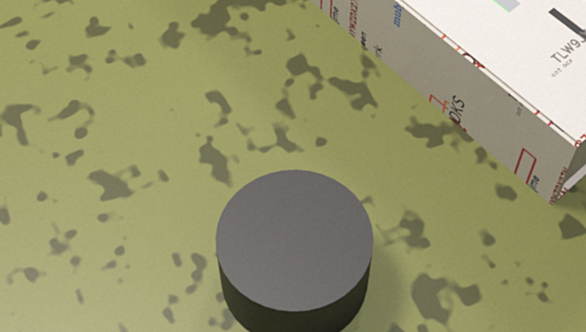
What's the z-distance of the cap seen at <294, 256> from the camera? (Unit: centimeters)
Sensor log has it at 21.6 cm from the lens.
21.6 cm

